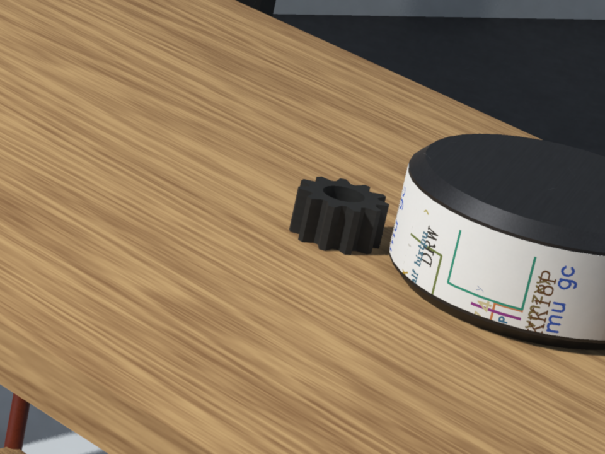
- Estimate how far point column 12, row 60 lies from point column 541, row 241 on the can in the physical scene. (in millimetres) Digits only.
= 235
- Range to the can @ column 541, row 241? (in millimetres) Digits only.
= 663
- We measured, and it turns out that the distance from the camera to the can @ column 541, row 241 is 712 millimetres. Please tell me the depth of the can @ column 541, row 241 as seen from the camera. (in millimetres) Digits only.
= 712
